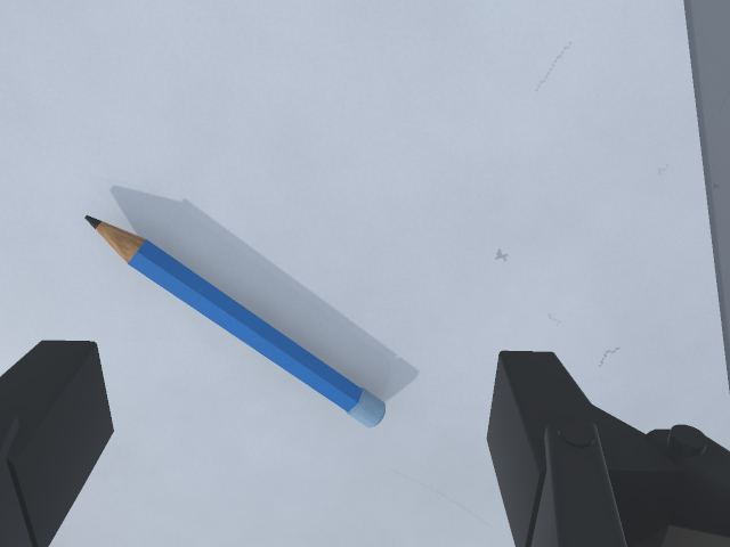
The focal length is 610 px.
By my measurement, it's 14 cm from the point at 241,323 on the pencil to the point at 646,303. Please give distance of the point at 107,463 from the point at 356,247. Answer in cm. 13 cm.
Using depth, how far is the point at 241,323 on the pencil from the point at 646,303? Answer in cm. 14 cm.
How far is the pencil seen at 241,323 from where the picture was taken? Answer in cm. 20 cm.
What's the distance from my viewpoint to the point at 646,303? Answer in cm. 22 cm.
